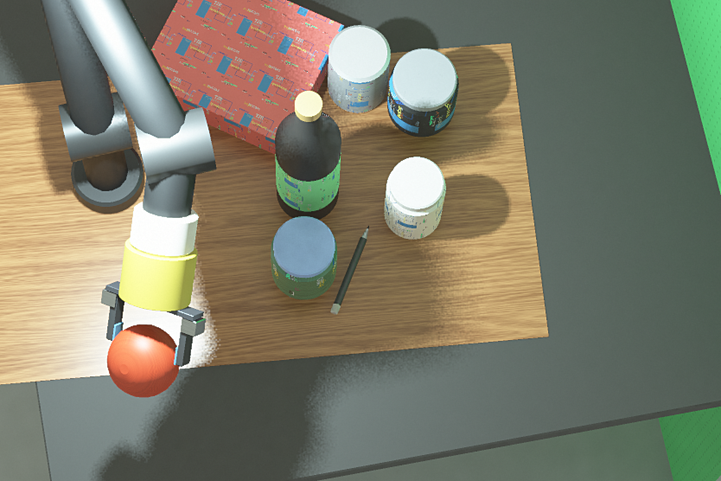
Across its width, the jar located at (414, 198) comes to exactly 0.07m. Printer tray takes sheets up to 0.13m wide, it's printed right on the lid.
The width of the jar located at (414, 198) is 0.07m.
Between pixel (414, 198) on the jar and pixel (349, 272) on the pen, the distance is 0.15m.
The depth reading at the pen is 2.76m.
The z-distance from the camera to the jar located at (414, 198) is 2.67m.
